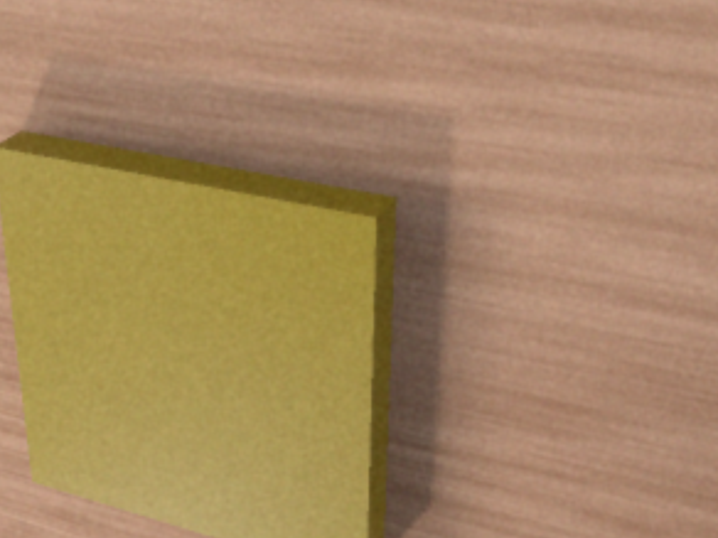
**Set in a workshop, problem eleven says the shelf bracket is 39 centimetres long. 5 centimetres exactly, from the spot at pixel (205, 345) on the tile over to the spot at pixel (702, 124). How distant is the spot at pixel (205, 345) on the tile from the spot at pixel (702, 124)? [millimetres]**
I get 50 millimetres.

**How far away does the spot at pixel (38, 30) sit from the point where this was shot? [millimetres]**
125 millimetres.

